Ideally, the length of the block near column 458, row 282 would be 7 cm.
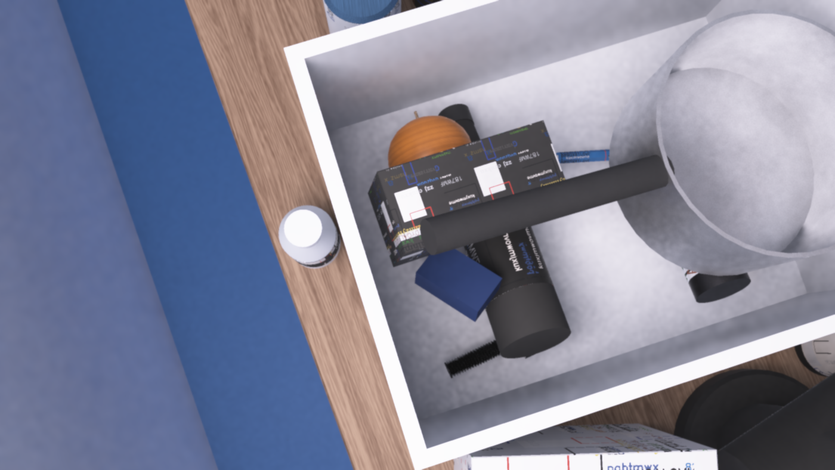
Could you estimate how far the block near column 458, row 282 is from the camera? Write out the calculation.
Physical span ≈ 6.0 cm
Opposite edges: (426, 259), (489, 300)
Span in pixels = √((489 − 426)² + (300 − 259)²) = 75 px
Focal length ≈ 890 px
Distance = focal length × physical span / span in pixels = 890 × 6.0 / 75 = 71.2 cm
